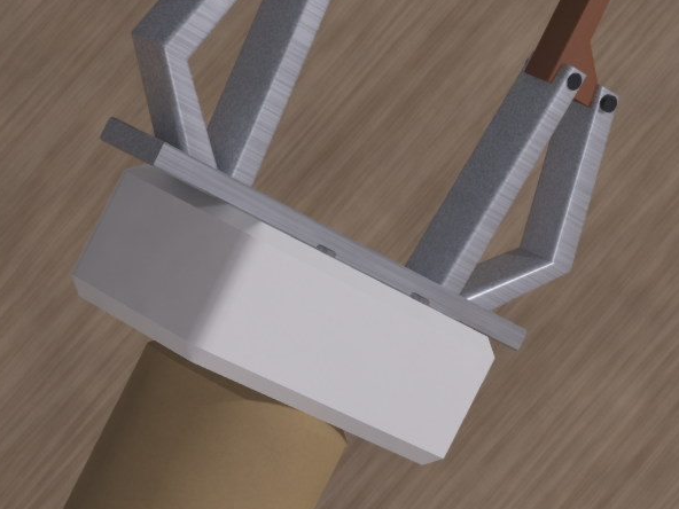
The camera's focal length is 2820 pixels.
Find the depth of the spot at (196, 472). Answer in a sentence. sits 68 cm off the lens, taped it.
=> The spot at (196, 472) is at a depth of 68 cm.
